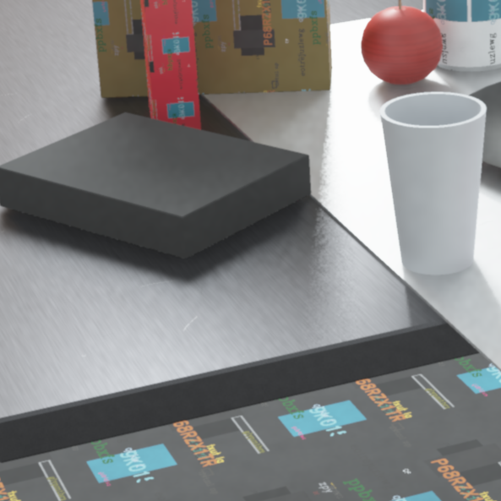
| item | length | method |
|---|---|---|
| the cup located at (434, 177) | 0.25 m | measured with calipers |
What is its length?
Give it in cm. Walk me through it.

True size: about 25.0 cm (your figure)
No estimate is needed, so the answer is 25.0 cm.
